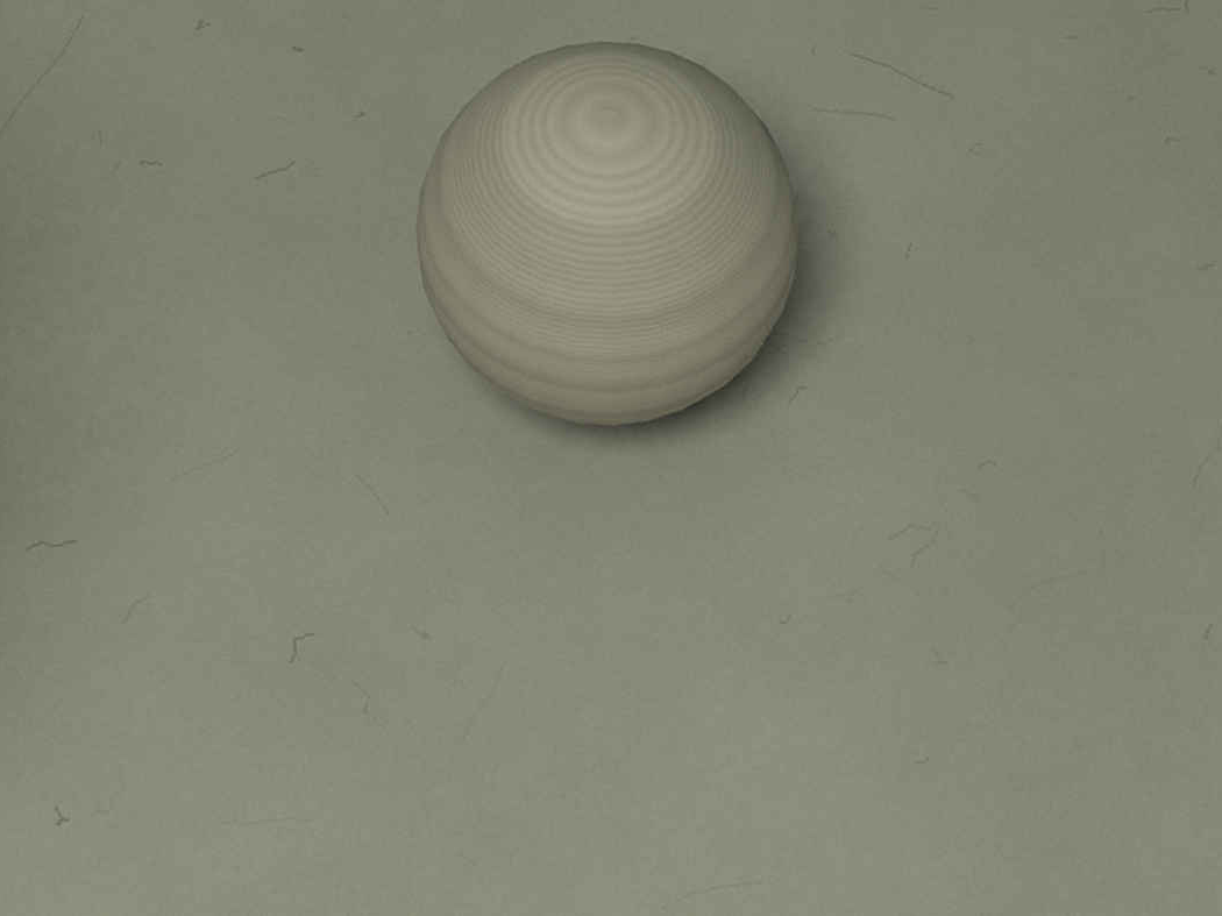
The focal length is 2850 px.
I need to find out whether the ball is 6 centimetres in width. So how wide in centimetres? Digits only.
4
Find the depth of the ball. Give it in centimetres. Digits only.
30
